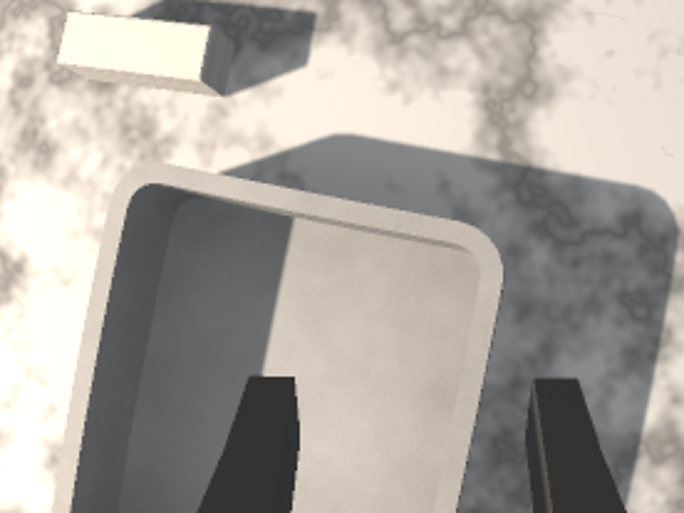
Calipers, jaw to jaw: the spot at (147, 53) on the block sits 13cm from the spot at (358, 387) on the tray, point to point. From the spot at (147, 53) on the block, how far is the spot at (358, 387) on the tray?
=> Based on your figure, 13cm.
